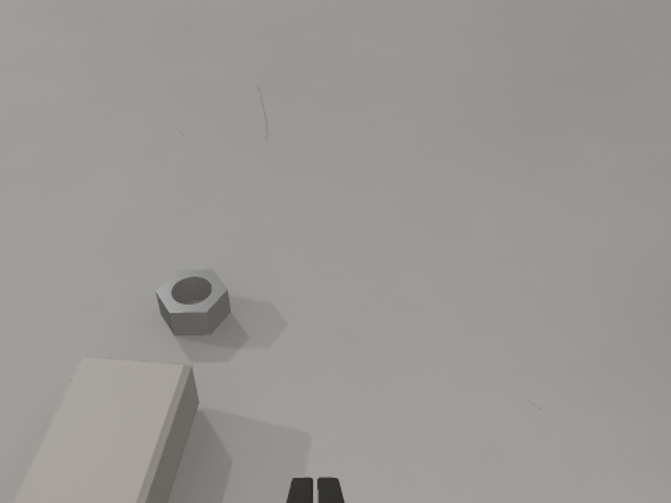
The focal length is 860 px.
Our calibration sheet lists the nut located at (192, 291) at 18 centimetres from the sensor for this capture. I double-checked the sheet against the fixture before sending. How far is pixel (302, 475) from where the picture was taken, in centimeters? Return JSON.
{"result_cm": 14.8}
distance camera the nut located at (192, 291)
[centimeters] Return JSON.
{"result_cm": 18}
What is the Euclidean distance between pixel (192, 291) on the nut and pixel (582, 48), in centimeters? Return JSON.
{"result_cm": 15.1}
